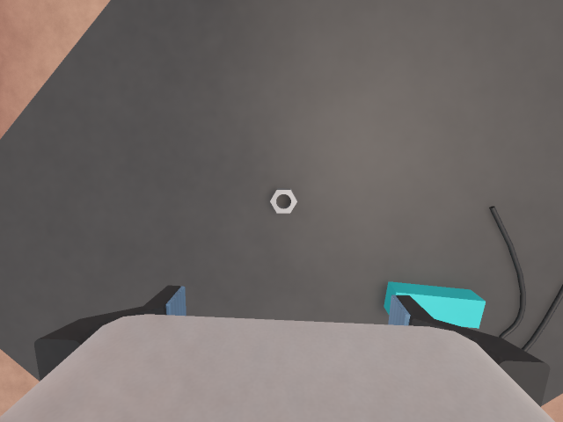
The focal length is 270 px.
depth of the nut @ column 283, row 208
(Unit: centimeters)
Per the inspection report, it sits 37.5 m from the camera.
37.5 m can't be right. It looks like about 37.5 cm.
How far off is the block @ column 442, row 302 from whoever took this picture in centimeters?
I'd say 37.5 cm.
